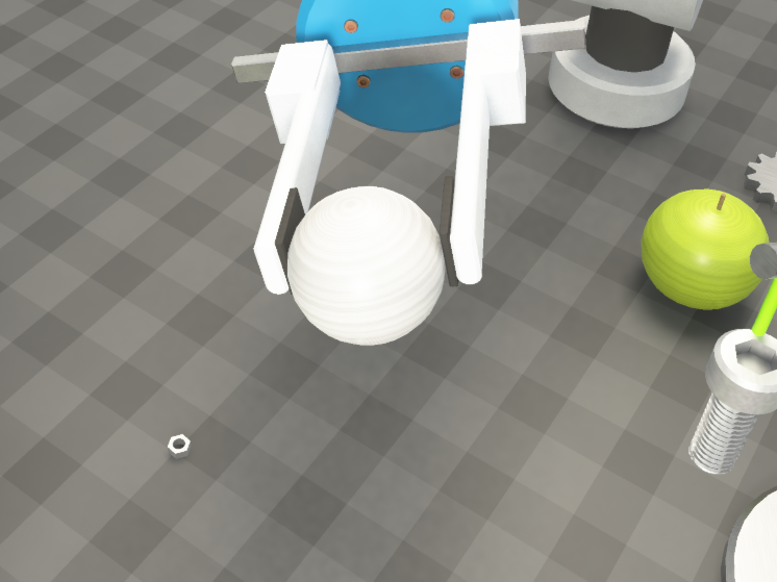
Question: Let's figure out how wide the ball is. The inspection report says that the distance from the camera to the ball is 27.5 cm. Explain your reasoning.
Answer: Depth = 27.5 cm (as stated)
Opposite edges: (288, 280), (442, 251)
Span in the image = sqrt((442 - 288)**2 + (280 - 251)**2) = 157 px
Focal length ~ 1060 px
Actual span = depth * span in the image / focal length = 27.5 * 157 / 1060 = 4.1 cm
